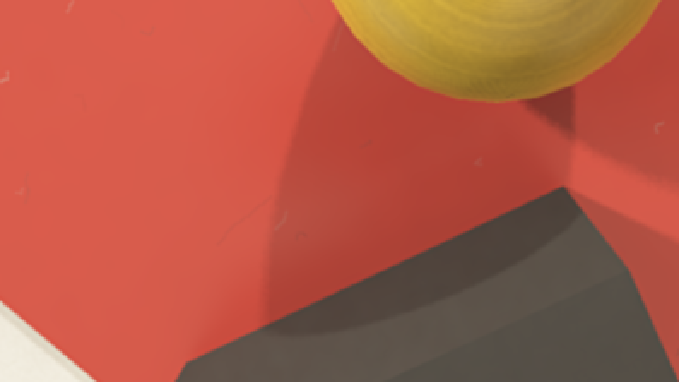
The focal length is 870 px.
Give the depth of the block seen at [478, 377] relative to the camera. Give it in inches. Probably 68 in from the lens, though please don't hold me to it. 5 in
